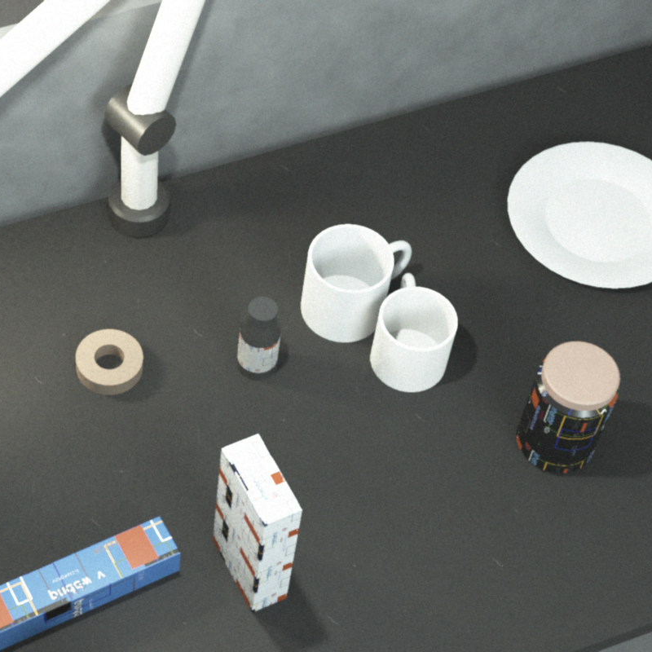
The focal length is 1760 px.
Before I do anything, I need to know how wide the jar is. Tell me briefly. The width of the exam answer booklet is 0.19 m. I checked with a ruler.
Somewhere near 0.08 m.
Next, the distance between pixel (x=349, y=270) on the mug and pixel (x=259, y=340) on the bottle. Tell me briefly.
~0.18 m
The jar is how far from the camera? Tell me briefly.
I'd estimate 1.71 m.
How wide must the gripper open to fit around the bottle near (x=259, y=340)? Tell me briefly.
0.04 m wide.
